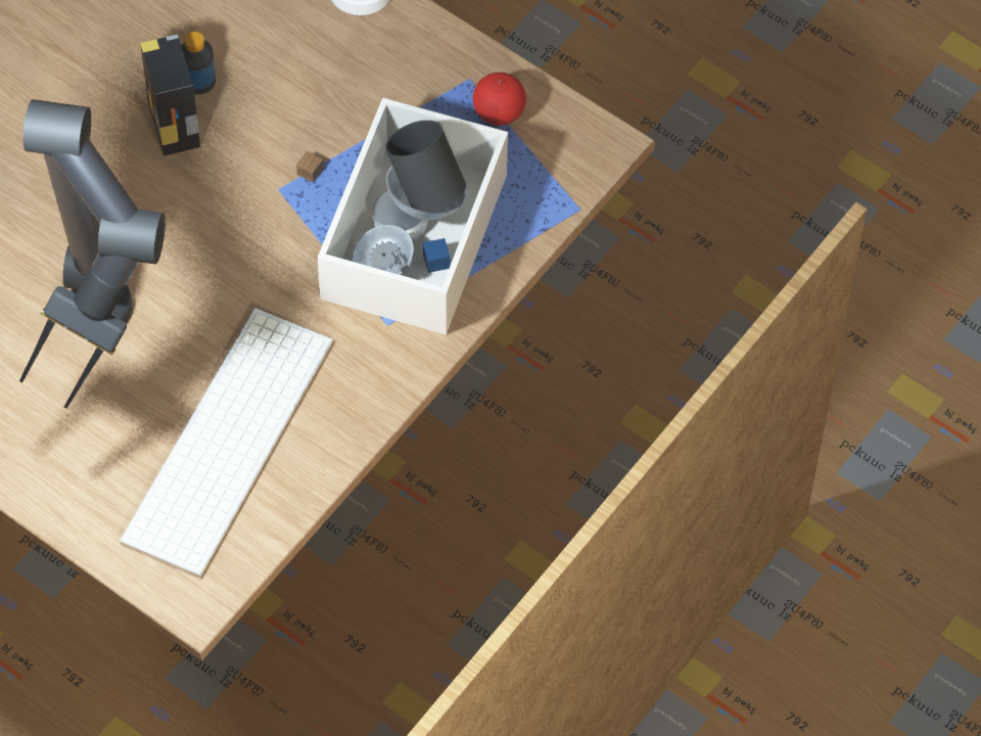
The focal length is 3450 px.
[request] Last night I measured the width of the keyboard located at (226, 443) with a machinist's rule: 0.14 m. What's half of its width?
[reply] It works out to 0.07 m.
